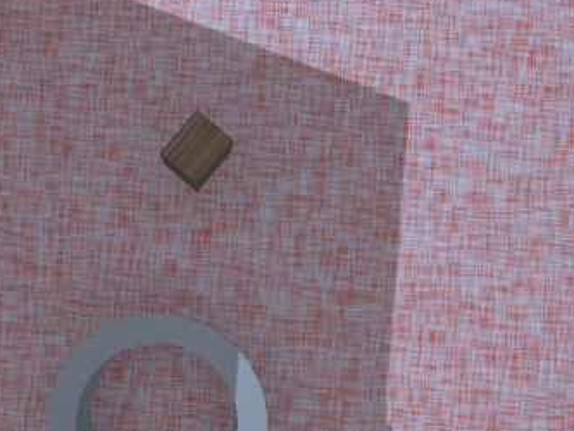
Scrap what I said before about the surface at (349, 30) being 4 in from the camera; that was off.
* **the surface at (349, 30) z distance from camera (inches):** 17
